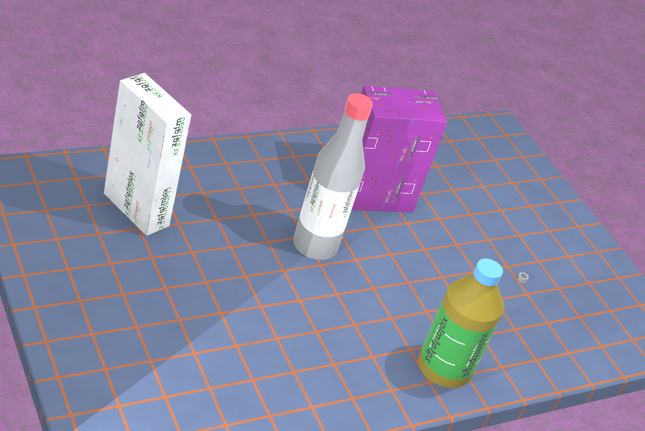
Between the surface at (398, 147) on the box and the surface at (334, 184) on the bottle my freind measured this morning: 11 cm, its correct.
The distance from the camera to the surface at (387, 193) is 117 cm.
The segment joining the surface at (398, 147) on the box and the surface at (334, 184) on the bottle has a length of 11 cm.
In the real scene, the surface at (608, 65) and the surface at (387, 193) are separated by 144 cm, point to point.
